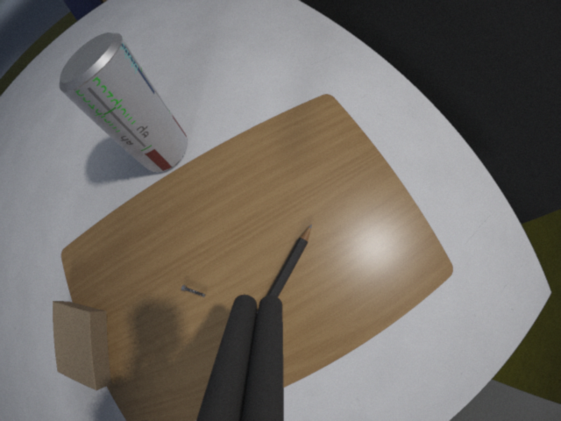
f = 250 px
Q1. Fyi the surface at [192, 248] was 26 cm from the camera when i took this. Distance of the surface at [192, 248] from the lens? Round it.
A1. 26 cm

